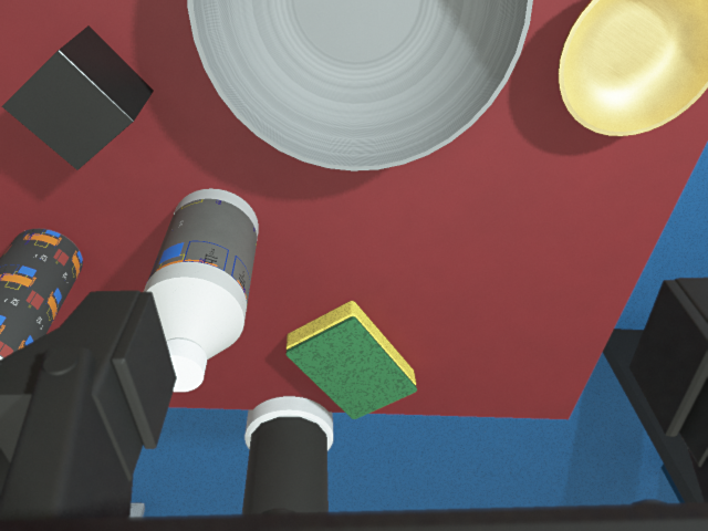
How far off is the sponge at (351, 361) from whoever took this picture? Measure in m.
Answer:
approx. 0.516 metres
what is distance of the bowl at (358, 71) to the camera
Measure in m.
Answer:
approx. 0.385 metres
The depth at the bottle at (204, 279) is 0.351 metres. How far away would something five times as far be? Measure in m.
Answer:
1.755 metres
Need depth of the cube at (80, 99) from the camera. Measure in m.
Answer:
approx. 0.338 metres
